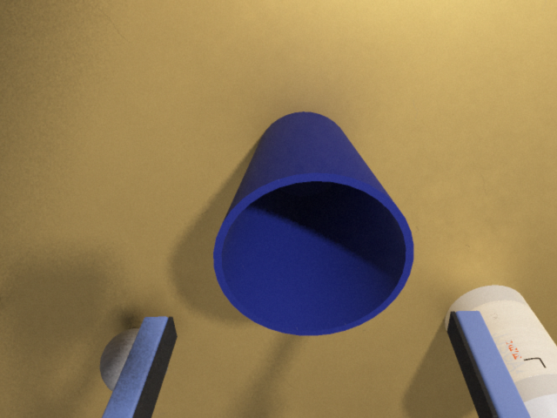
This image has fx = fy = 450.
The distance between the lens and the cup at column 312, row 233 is 9.1 in.
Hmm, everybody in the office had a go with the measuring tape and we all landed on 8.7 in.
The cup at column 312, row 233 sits 8.7 in from the camera.
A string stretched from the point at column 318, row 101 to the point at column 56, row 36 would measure 4.9 in.
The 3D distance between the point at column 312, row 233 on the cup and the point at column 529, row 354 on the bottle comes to 5.3 in.
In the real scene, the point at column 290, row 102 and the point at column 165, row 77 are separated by 2.4 in, point to point.
